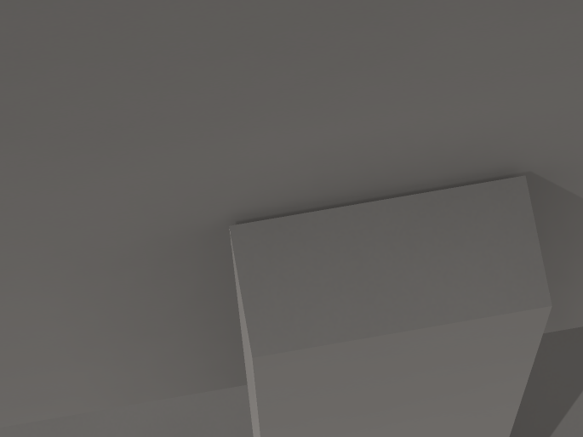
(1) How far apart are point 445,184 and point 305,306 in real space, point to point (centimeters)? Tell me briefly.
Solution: Looks like 3.5 centimeters.
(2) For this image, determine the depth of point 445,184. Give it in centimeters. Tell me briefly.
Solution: The camera is 53.2 centimeters from point 445,184.
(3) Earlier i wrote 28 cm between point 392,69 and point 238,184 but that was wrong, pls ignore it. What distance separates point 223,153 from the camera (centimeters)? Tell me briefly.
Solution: Maybe 48.9 centimeters.
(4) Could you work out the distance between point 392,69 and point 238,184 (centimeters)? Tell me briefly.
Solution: About 5.7 centimeters, straight-line.
